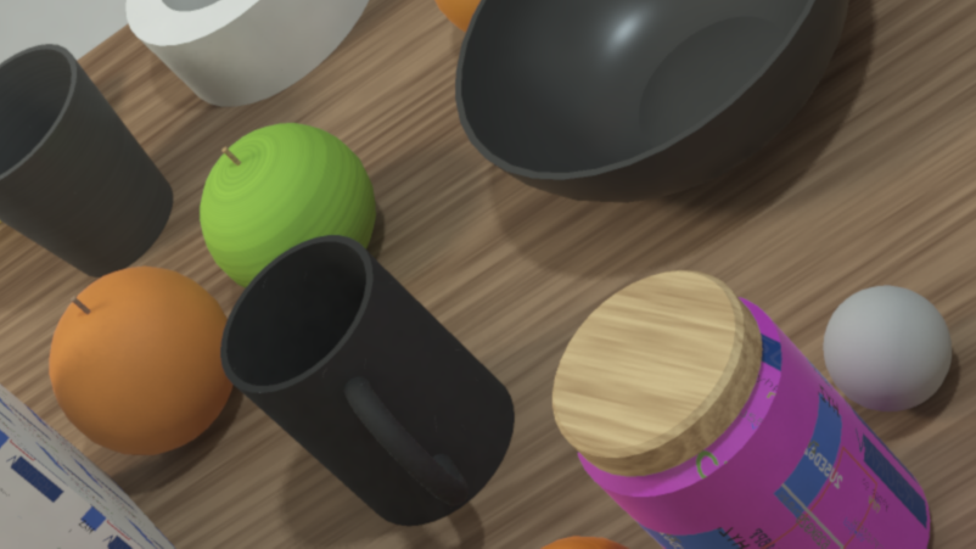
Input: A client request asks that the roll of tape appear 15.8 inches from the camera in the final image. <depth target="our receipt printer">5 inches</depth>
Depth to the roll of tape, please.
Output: 52.4 inches.
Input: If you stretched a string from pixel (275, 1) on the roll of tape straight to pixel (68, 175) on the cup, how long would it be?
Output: 4.9 inches.
